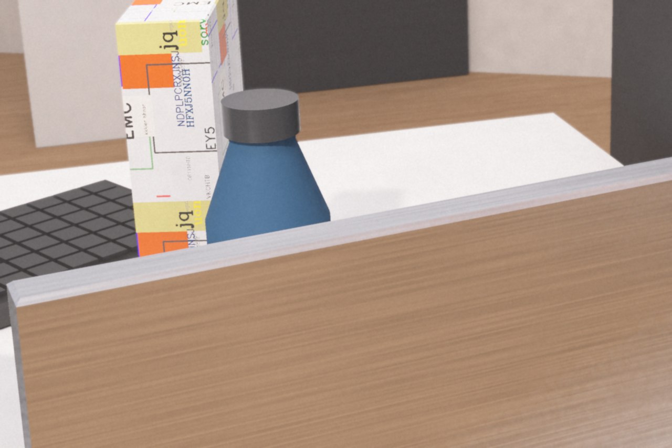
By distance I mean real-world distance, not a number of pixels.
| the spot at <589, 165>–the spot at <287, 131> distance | 442 mm |
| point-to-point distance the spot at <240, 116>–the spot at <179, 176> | 61 mm |
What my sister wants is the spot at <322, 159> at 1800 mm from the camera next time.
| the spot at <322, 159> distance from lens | 1013 mm |
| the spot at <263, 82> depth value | 3705 mm |
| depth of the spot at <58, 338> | 255 mm |
